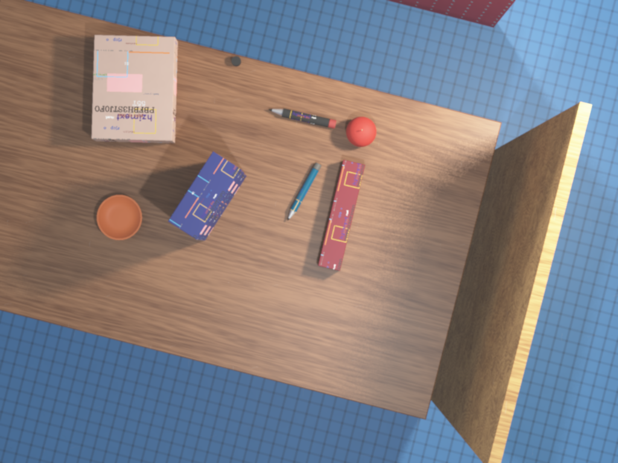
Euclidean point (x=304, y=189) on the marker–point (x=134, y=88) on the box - 0.38 metres
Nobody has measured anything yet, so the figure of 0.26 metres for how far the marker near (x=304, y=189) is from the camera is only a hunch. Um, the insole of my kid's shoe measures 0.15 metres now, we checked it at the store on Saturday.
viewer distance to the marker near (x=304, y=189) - 2.57 metres
